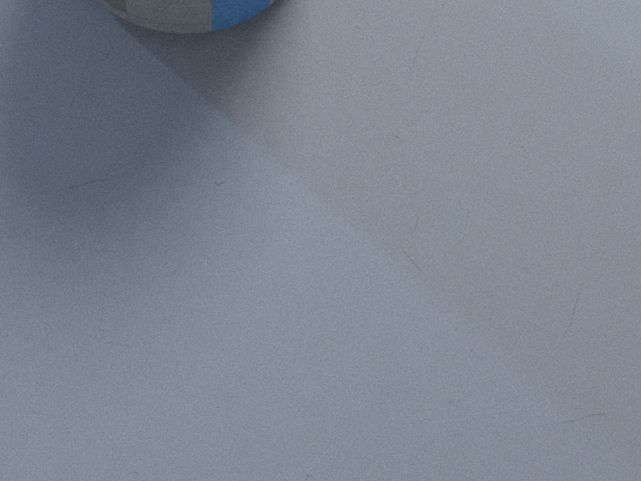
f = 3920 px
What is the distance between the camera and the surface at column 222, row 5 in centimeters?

120cm

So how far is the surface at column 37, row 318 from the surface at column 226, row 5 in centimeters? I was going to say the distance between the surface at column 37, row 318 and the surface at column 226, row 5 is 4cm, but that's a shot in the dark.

11cm

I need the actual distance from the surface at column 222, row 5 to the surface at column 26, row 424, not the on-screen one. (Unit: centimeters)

14cm

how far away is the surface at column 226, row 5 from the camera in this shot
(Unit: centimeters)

120cm

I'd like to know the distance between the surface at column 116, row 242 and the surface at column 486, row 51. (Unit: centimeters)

13cm

